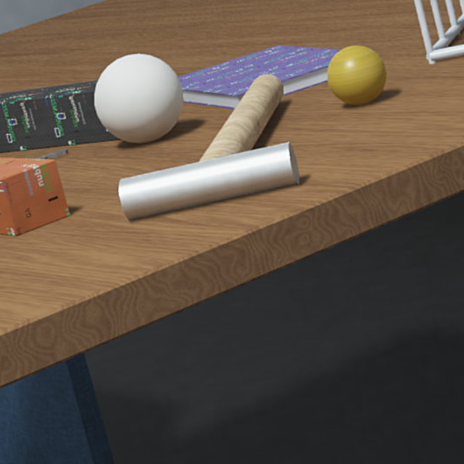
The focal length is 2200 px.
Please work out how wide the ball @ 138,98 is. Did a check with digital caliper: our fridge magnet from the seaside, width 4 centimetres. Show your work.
Depth ≈ 163.0 cm
Edges: (94, 98), (182, 98)
Size in the image = 182 − 94 = 88 px
Real size = depth × size in the image ÷ focal length = 163.0 × 88 ÷ 2200 = 6.5 cm
